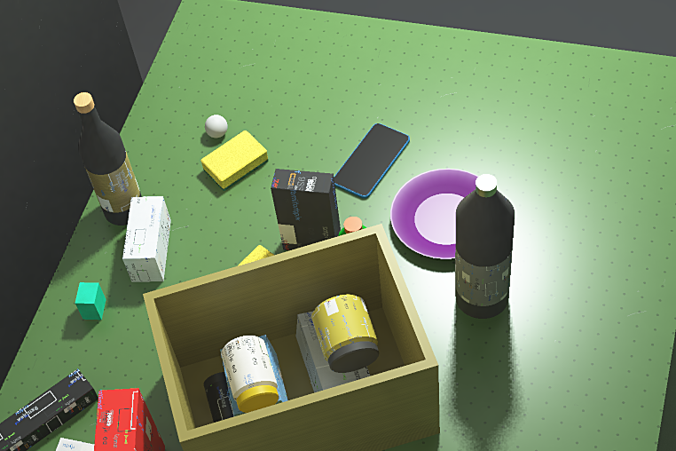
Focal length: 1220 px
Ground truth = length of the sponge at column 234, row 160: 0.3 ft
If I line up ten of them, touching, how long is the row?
3 ft.
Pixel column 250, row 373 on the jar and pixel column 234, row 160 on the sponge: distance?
1.5 ft.
